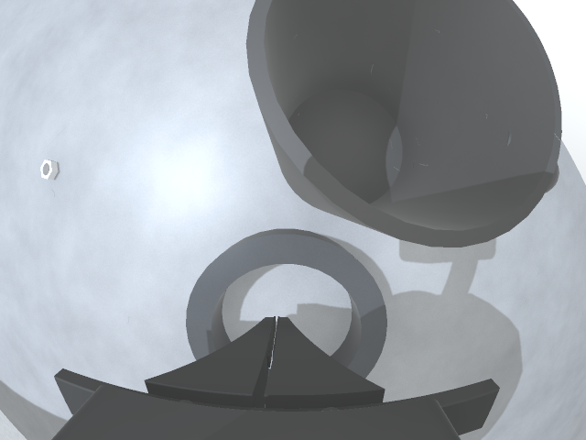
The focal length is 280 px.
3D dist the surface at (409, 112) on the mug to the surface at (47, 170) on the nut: 24 cm
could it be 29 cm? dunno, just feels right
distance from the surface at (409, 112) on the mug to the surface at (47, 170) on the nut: 24 cm
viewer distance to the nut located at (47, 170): 15 cm
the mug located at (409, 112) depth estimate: 12 cm
